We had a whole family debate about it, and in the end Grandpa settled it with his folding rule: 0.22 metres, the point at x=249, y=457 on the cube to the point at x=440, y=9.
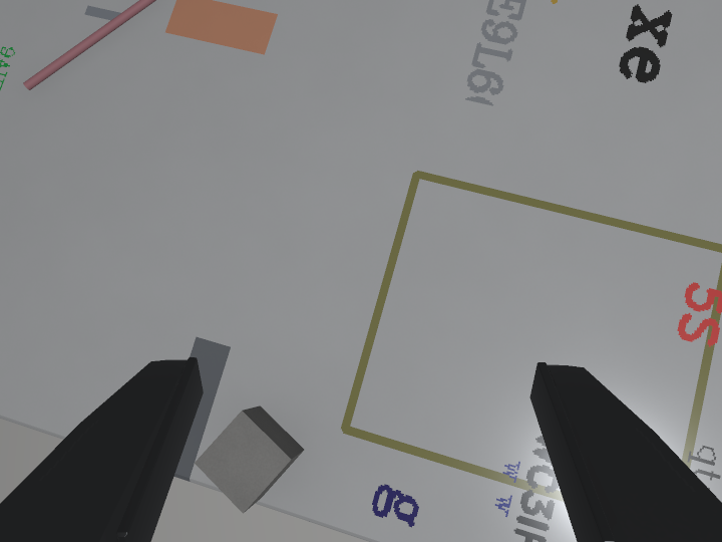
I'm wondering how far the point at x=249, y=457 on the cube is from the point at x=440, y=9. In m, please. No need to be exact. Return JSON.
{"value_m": 0.22}
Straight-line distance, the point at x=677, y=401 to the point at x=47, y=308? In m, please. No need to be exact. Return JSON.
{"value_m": 0.28}
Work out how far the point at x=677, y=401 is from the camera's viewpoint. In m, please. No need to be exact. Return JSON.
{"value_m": 0.24}
